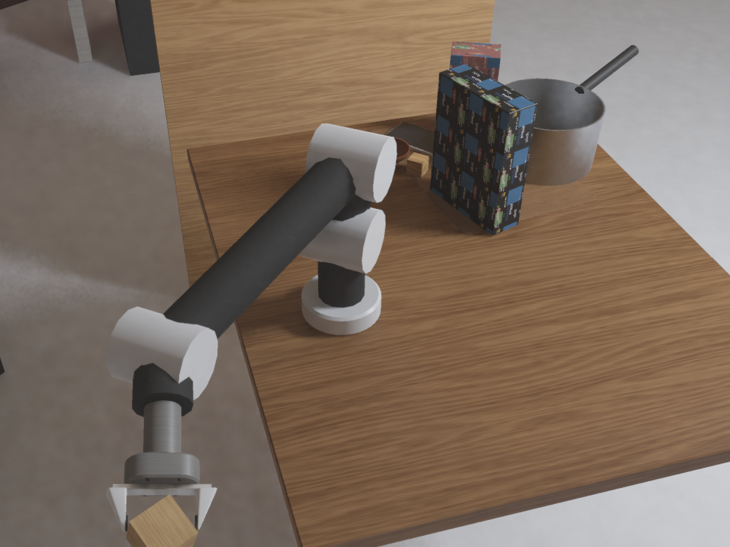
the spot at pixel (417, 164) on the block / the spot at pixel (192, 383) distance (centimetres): 74
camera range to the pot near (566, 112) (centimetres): 171
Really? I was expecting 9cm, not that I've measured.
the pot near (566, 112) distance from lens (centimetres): 171
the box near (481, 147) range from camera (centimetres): 143
